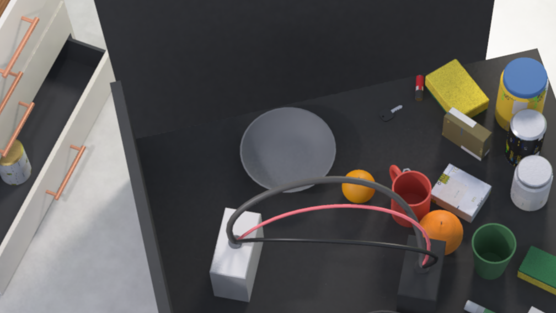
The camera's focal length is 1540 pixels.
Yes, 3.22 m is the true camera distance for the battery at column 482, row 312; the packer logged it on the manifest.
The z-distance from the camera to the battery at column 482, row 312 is 3.22 m.
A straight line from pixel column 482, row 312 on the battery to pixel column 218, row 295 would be 0.56 m long.
